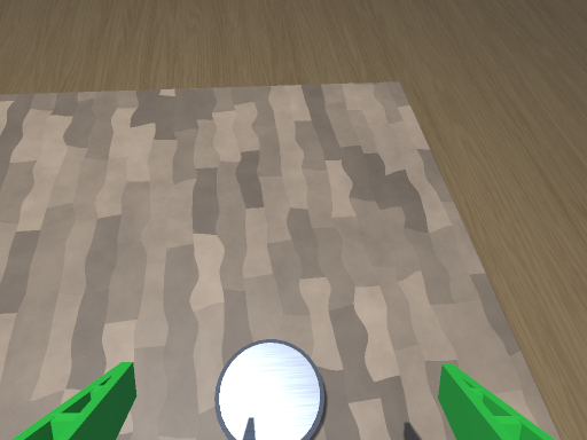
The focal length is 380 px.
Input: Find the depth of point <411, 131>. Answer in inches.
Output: 20.3 inches
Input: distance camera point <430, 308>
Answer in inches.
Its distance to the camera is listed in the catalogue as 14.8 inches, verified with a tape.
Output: 14.8 inches
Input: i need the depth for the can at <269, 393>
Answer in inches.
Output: 11.5 inches
